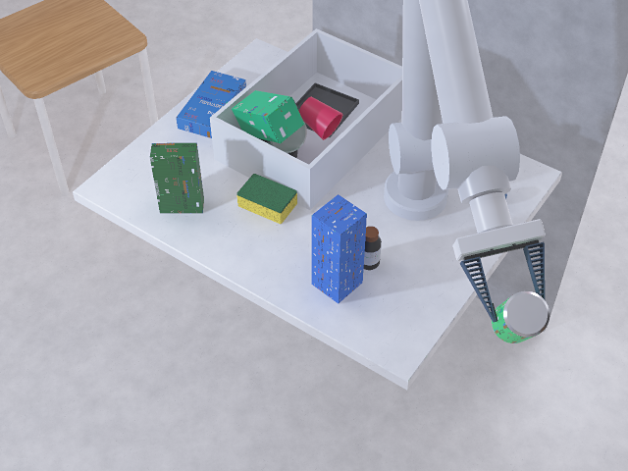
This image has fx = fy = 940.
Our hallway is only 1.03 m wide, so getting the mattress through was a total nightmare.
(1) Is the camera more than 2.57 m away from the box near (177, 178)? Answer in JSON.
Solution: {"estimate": false}
